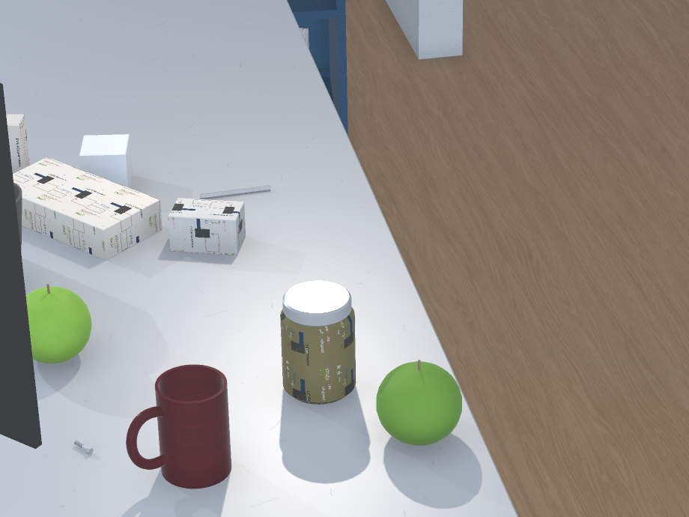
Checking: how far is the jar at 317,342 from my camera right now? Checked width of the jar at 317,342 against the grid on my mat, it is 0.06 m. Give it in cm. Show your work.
True span = 6.0 cm (from the question)
Edges: (281, 343), (354, 341)
Apparent span = sqrt((354 - 281)^2 + (343 - 341)^2) = 73 px
Focal length ≈ 2010 px
Distance = focal length * true span / apparent span = 2010 * 6.0 / 73 = 165.2 cm
